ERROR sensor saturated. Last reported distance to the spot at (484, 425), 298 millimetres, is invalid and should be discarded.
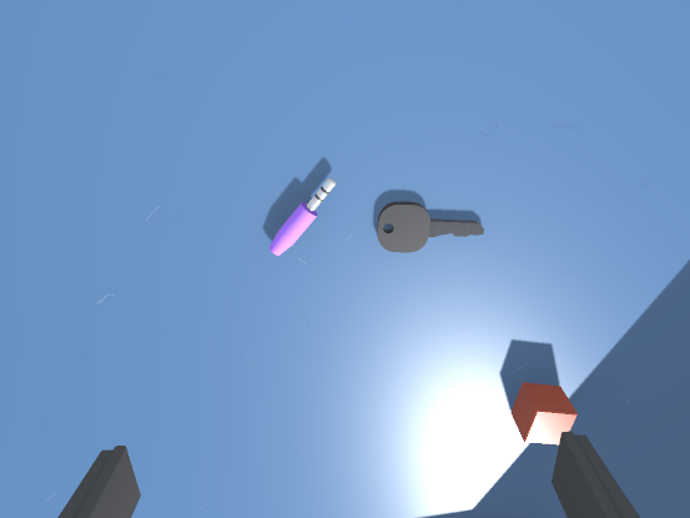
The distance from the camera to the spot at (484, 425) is 233 millimetres.
